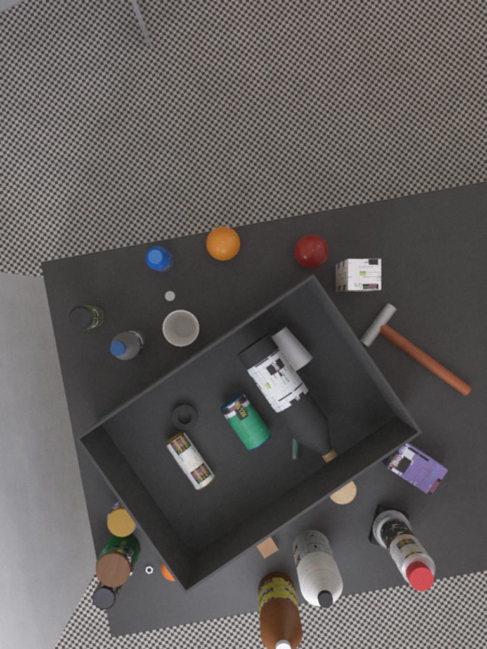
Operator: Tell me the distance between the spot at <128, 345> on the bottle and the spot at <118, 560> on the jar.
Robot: Approximately 0.48 m
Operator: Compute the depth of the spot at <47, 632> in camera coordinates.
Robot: Approximately 1.76 m
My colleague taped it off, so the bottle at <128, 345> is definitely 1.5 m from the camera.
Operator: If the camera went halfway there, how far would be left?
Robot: 0.75 m
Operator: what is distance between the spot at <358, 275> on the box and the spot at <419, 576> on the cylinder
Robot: Approximately 0.58 m
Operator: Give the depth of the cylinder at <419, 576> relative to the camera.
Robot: Approximately 1.35 m
